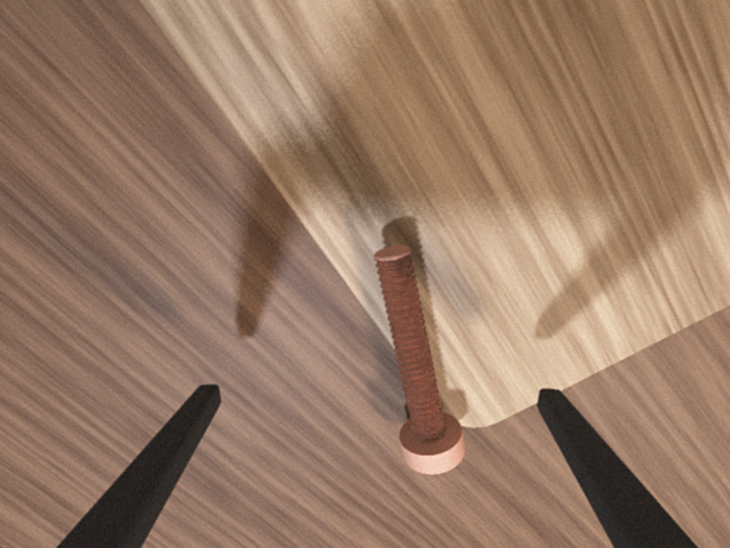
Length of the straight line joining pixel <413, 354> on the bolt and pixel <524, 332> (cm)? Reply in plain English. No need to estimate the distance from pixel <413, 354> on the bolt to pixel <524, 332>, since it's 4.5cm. Using the given value, 4.5cm.
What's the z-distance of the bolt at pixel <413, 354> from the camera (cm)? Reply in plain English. The camera is 14cm from the bolt at pixel <413, 354>.
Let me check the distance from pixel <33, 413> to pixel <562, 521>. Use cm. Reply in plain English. 22.6cm
